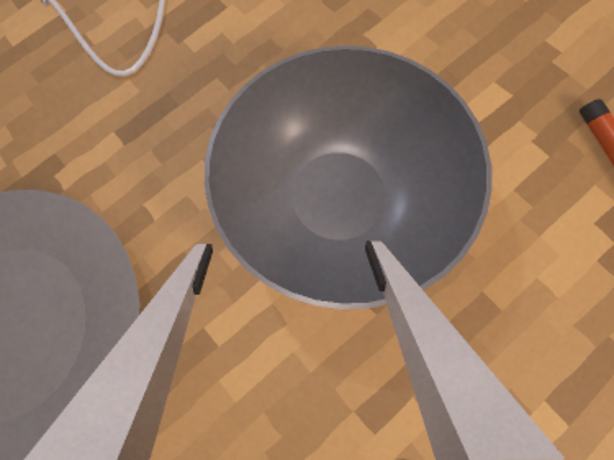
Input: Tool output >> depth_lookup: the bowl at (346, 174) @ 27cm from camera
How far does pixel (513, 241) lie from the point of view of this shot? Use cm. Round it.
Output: Roughly 26cm
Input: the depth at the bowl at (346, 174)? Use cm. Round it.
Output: 27cm
